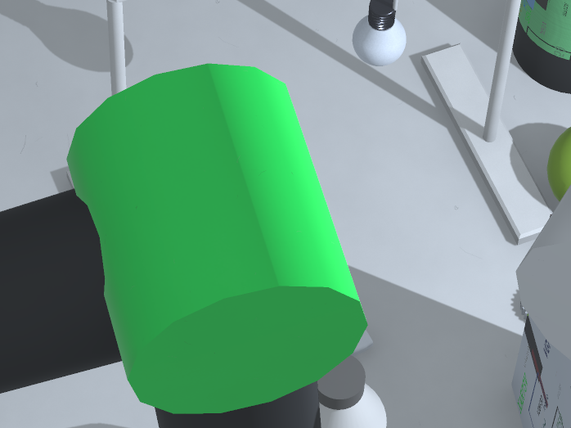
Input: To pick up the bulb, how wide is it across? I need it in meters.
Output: 0.03
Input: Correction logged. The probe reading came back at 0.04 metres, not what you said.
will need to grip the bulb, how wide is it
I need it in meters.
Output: 0.04
